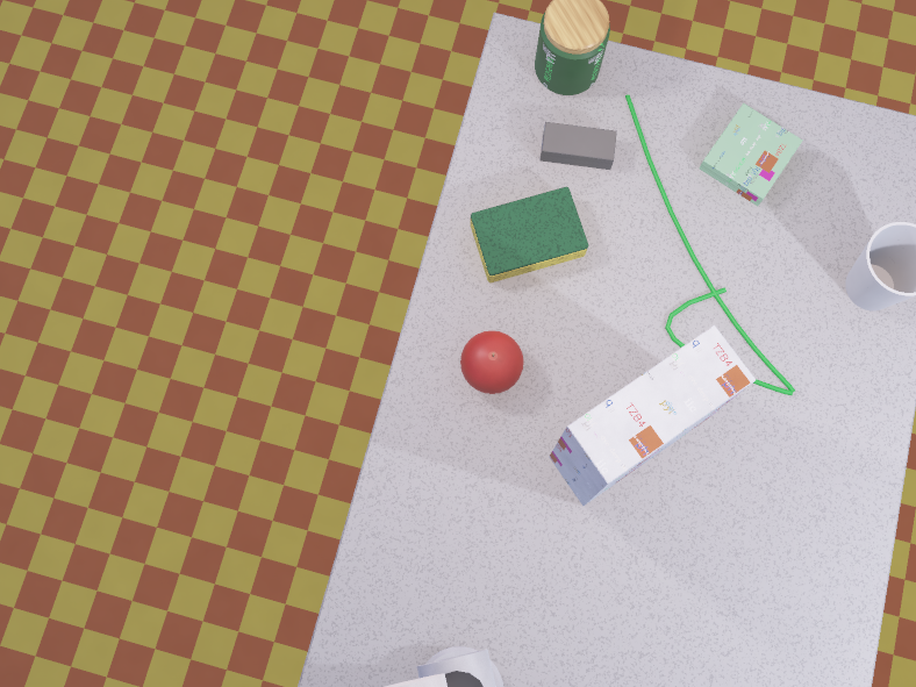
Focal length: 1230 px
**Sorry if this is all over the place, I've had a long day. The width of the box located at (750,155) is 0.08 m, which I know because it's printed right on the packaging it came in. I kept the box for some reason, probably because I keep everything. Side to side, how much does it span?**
0.08 m

